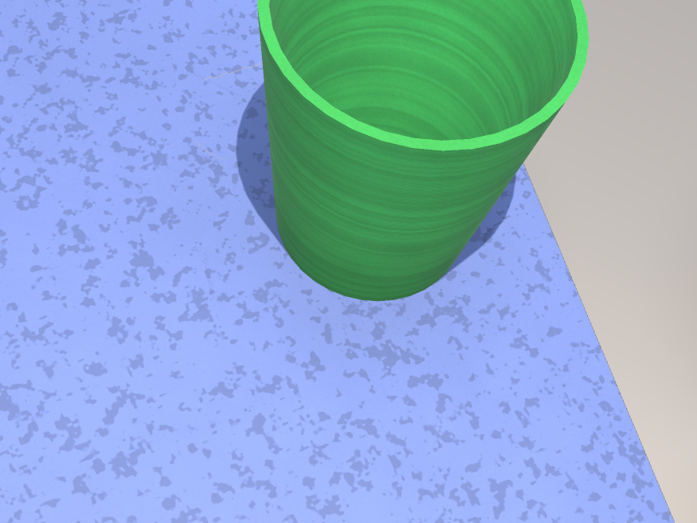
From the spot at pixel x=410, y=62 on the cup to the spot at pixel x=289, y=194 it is 63 mm.
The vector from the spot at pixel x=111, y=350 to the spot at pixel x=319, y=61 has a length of 105 mm.
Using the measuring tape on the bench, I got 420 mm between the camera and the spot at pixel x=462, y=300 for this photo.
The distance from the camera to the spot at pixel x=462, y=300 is 420 mm.
